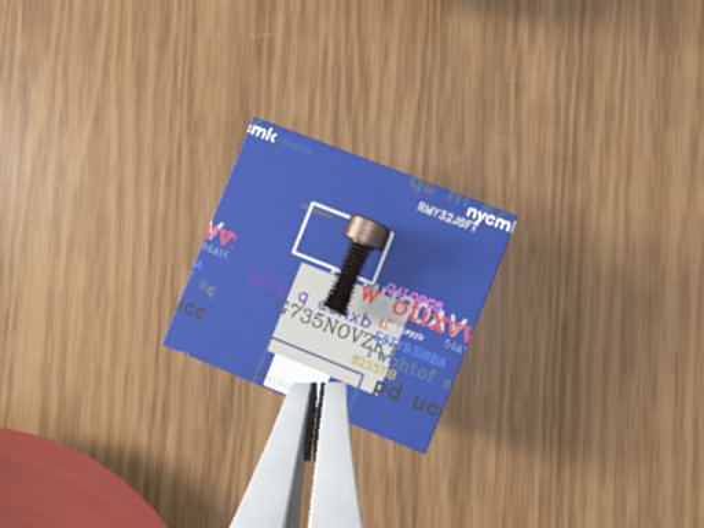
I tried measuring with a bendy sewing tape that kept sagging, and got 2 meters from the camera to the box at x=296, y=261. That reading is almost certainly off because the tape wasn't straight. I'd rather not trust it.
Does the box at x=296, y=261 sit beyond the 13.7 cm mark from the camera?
Yes

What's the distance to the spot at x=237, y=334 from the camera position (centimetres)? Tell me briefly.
20 cm, roughly.

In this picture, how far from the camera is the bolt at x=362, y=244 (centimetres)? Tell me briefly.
Somewhere near 18.3 cm.

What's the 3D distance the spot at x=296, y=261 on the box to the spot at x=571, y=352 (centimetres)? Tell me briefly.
15.8 cm or so.

